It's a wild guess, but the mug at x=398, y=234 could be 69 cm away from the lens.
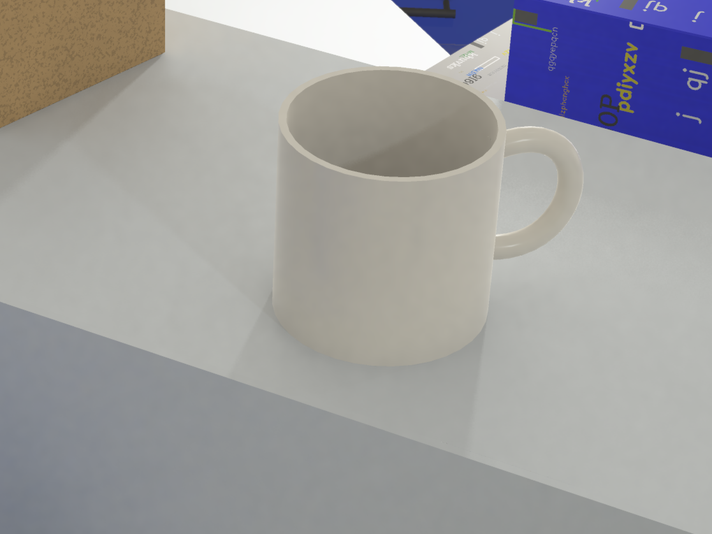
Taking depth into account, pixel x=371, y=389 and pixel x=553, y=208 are 10.6 cm apart.
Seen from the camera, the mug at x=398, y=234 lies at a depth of 76.6 cm.
